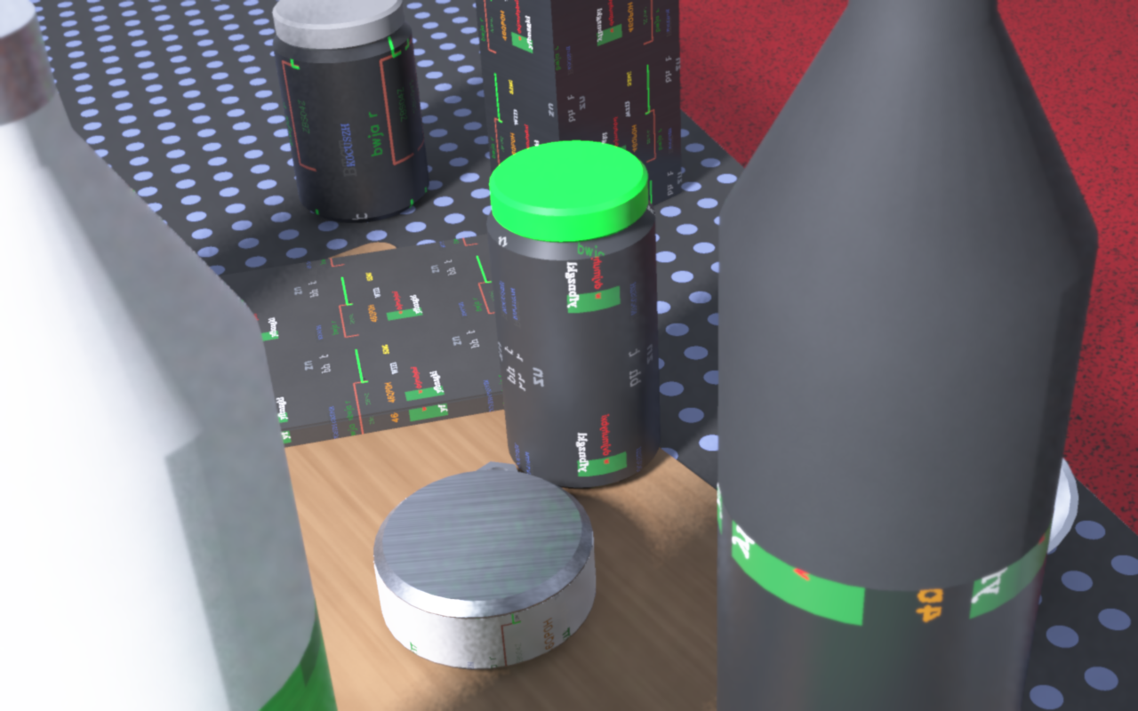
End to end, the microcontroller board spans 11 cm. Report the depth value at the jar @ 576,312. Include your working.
True size ≈ 14.8 cm
Opposite edges: (566, 141), (585, 489)
Size in the image = sqrt((585 - 566)^2 + (489 - 141)^2) = 349 px
Focal length ≈ 1480 px
Depth = focal length * true size / size in the image = 1480 * 14.8 / 349 = 62.8 cm
